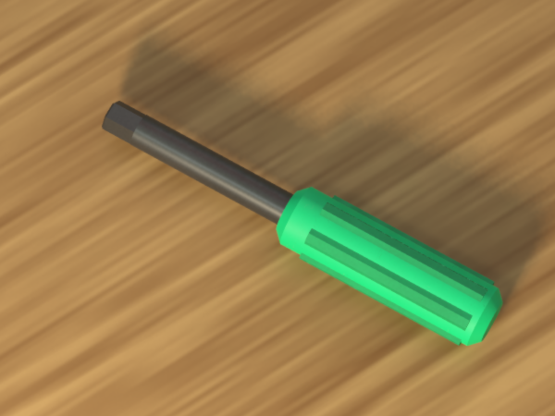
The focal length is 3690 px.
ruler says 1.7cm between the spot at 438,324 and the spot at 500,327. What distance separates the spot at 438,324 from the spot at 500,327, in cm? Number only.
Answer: 1.7
